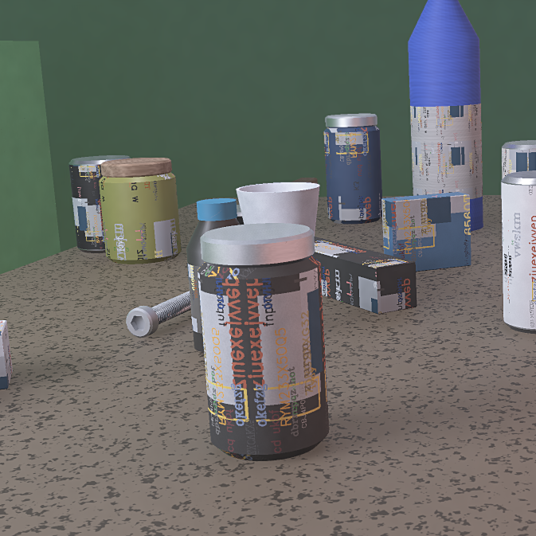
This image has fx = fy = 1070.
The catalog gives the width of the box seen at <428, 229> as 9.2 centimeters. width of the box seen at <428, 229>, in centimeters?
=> 9.2 centimeters.
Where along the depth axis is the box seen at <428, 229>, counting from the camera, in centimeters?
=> 109.5 centimeters.
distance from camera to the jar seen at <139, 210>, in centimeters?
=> 118.2 centimeters.
